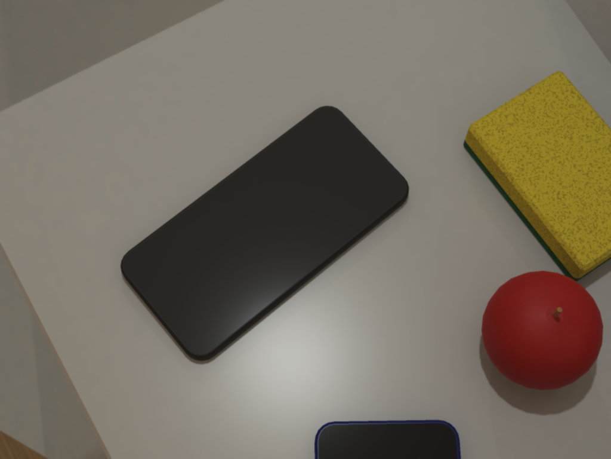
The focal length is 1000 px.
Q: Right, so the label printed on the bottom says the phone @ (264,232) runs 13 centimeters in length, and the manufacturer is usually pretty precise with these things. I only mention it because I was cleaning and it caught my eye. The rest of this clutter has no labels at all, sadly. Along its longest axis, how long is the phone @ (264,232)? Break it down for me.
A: Physical size = 13.0 cm (as stated)
So the length is 13.0 cm.
